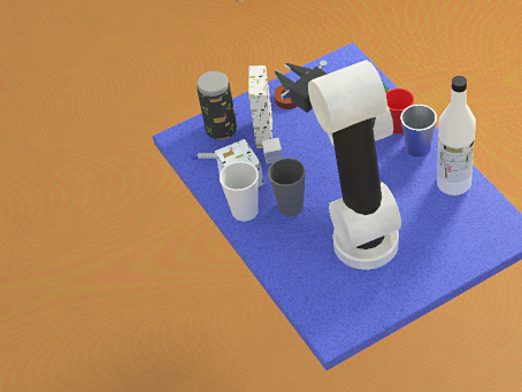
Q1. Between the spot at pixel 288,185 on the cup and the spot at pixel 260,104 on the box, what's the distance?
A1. 0.22 m

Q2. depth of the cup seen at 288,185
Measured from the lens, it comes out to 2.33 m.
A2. 2.33 m

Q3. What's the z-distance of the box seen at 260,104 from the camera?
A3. 2.44 m

